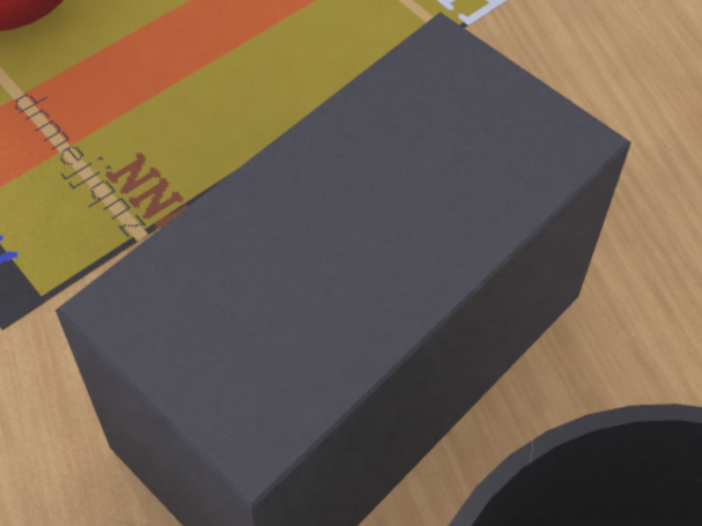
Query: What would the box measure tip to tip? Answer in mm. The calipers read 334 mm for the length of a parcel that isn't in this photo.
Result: 145
